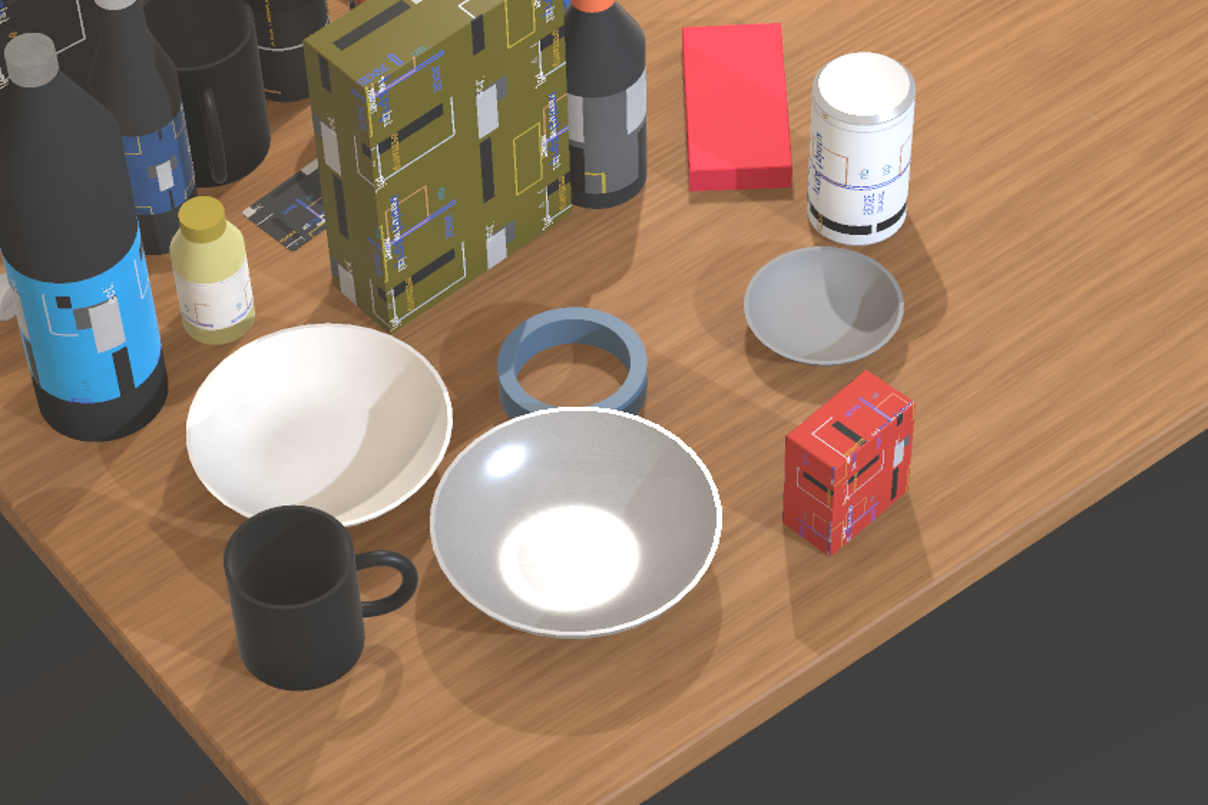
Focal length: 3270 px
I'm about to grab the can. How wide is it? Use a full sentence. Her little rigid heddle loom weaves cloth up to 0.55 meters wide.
The span of the can from edge to edge is 0.07 meters.
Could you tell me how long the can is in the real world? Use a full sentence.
Along its longest axis, the can measures 0.13 meters.
